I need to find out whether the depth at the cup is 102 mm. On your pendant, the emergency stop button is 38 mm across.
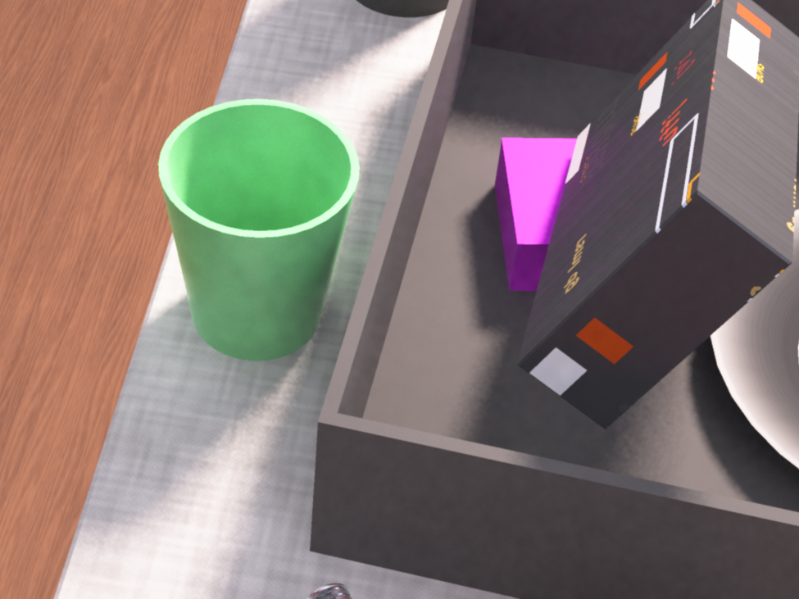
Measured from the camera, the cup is 691 mm away.
